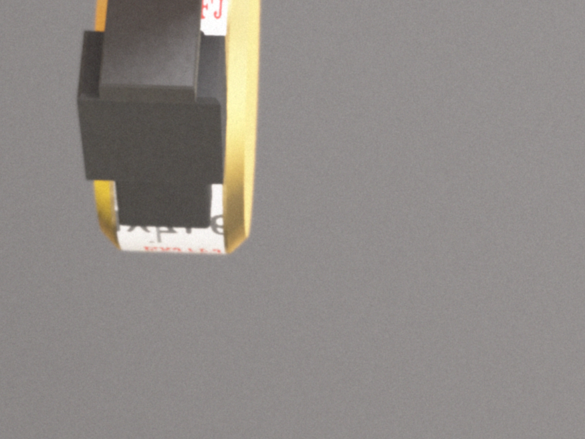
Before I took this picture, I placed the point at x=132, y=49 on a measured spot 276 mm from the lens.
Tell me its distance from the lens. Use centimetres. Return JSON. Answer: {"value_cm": 27.6}
